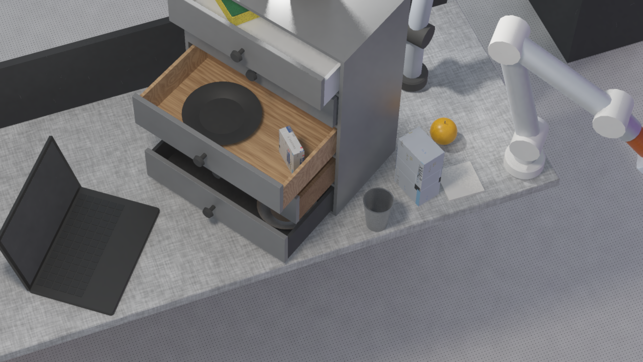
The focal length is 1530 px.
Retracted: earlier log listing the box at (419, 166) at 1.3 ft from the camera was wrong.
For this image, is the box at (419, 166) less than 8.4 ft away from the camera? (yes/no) no
